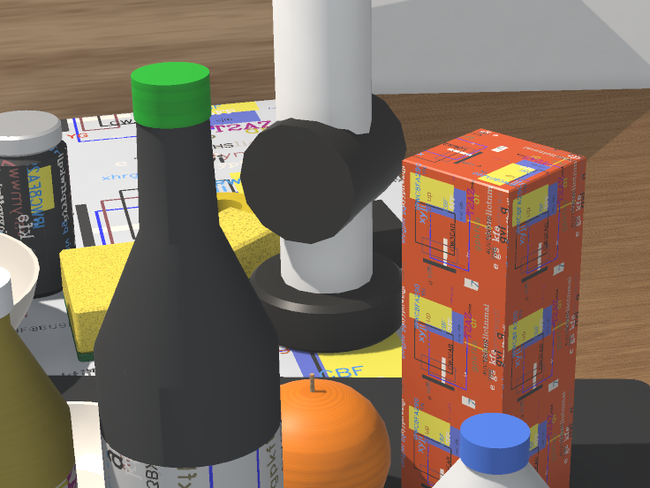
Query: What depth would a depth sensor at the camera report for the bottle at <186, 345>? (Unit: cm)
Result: Approx. 58.1 cm
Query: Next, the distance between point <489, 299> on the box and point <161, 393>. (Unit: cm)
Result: Approx. 23.1 cm
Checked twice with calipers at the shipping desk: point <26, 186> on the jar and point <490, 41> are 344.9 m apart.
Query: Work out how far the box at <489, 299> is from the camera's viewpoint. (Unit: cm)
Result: Approx. 75.9 cm
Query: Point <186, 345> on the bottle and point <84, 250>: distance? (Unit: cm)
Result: Approx. 50.3 cm
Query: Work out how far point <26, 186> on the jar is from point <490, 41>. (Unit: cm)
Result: Roughly 344.9 cm. The 344.9 m figure must have the wrong number or unit.
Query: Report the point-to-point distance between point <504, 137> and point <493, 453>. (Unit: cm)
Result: Approx. 21.3 cm
